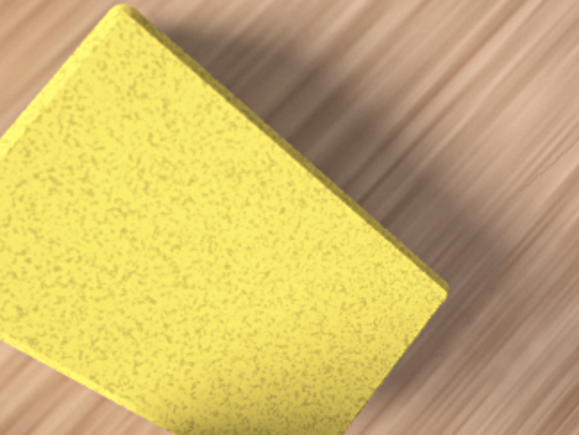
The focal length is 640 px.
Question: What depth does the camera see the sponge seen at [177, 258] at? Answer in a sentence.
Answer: The depth of the sponge seen at [177, 258] is 5 in.

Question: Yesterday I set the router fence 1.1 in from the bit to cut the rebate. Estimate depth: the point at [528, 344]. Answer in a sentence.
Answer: The point at [528, 344] is at a depth of 8.1 in.

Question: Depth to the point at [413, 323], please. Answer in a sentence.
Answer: The point at [413, 323] has a depth from the camera of 5.8 in.

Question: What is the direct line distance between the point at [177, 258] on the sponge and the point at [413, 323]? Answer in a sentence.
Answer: The point at [177, 258] on the sponge and the point at [413, 323] are 2.2 in apart.

